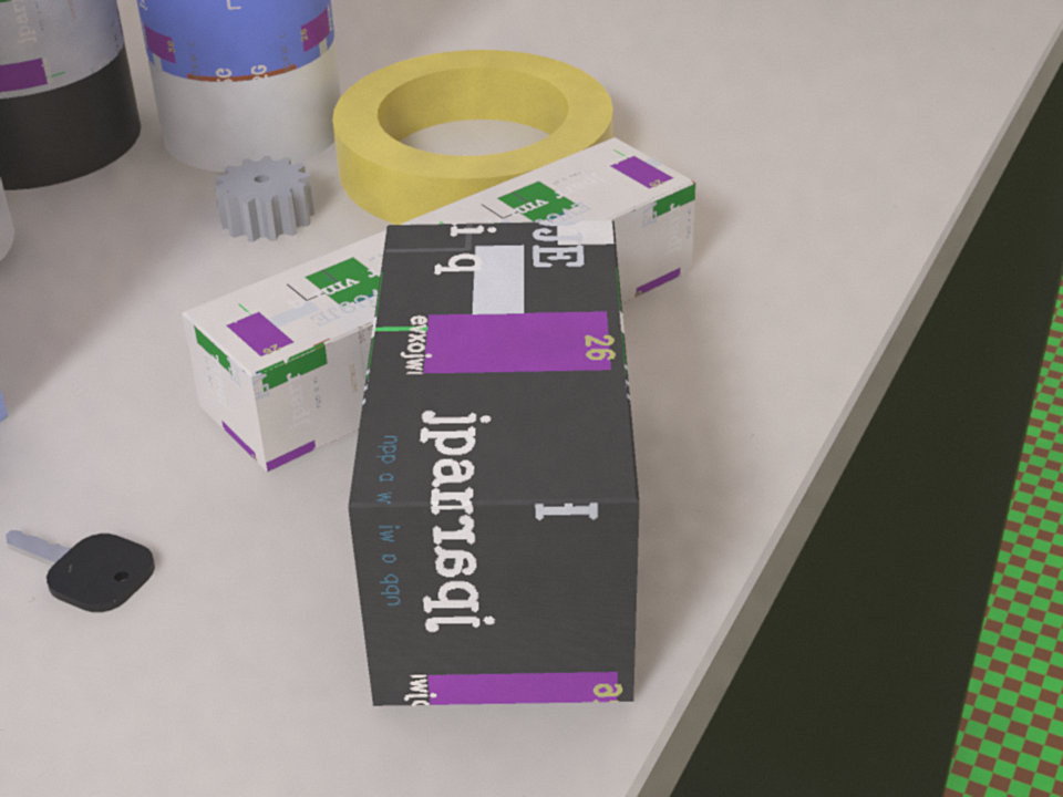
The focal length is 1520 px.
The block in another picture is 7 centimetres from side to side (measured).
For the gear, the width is 4 centimetres.
